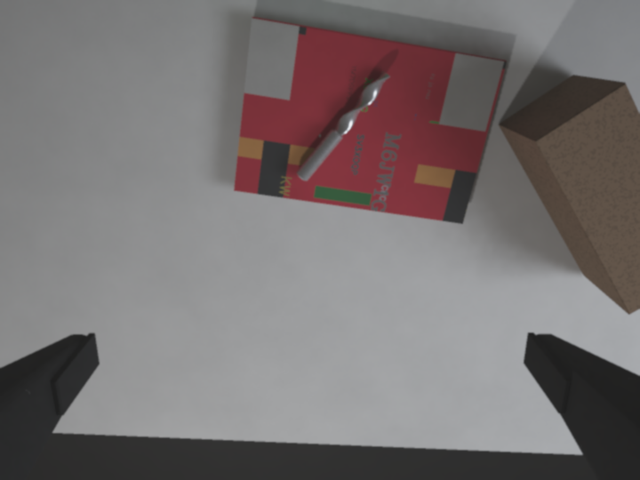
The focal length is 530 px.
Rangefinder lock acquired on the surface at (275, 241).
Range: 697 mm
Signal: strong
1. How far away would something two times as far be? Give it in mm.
1394 mm
